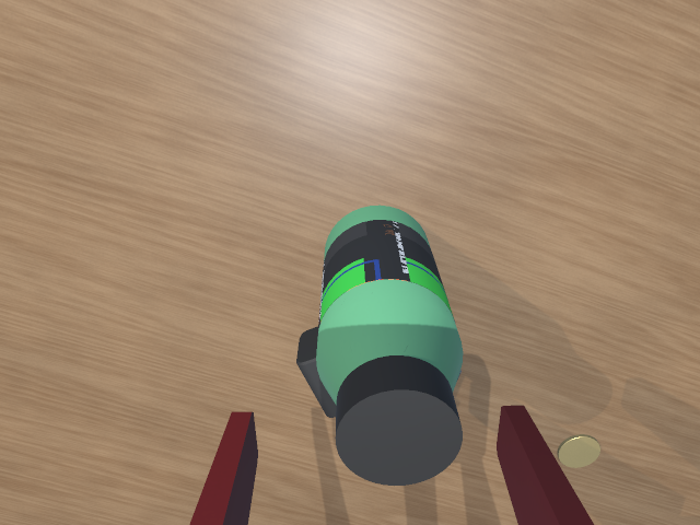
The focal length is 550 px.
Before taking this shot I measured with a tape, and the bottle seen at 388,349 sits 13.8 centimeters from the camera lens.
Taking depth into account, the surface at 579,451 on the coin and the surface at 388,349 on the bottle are 17.7 centimeters apart.
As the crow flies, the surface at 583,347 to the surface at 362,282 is 13.3 centimeters.
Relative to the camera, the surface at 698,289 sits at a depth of 23 centimeters.
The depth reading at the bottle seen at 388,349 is 13.8 centimeters.
